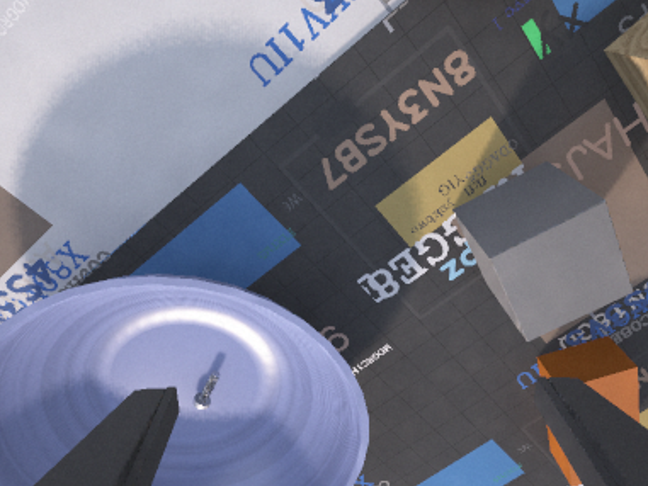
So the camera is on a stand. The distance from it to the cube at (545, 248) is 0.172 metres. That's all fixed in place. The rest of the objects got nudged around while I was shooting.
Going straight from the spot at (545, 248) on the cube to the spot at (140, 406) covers 0.132 metres.
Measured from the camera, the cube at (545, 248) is 0.172 metres away.
